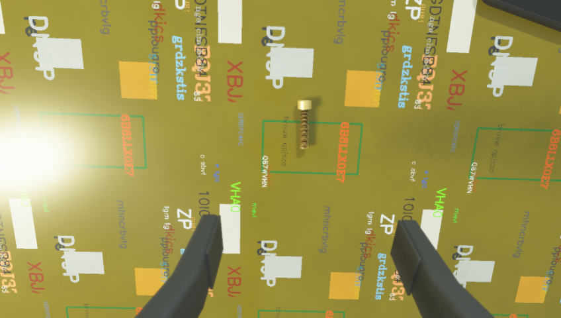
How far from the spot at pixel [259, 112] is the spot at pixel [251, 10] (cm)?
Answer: about 6.4 centimetres
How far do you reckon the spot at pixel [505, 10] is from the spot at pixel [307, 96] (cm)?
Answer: about 13.7 centimetres
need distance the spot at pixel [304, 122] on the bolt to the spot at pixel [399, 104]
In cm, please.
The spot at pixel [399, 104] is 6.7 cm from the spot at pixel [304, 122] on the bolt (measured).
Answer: 6.7 centimetres
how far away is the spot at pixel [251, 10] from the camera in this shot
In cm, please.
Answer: about 19.3 centimetres
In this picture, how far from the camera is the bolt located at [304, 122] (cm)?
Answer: about 20.2 centimetres
